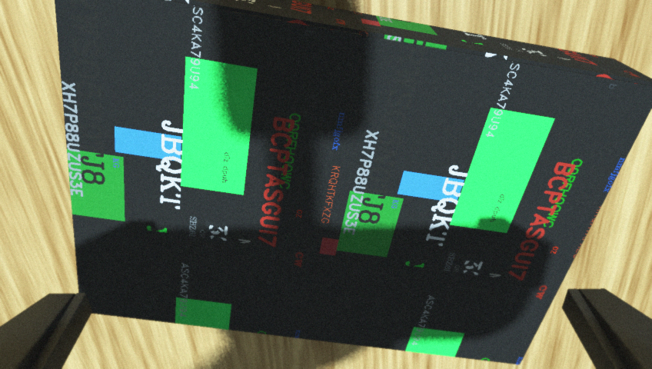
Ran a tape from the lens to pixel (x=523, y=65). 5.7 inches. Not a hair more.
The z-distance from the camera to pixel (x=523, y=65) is 5.7 inches.
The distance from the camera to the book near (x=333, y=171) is 6.3 inches.
